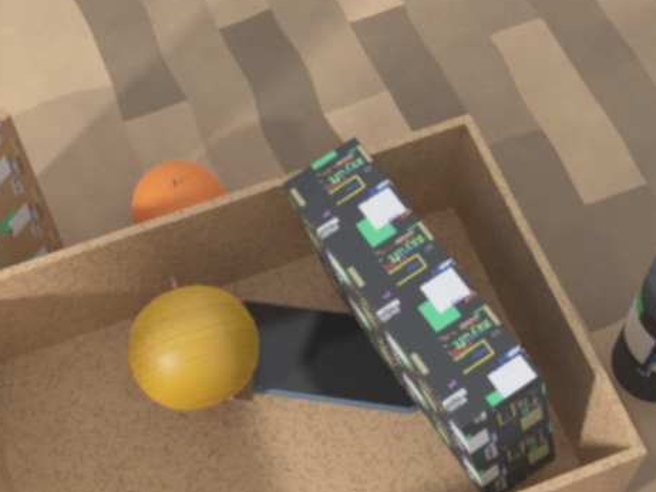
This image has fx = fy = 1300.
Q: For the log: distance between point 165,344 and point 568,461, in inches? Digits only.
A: 11.7
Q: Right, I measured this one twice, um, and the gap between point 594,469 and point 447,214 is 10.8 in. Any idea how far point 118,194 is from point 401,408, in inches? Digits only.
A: 11
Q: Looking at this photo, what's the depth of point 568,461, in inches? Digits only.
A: 35.4
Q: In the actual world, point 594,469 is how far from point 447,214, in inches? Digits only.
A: 10.8
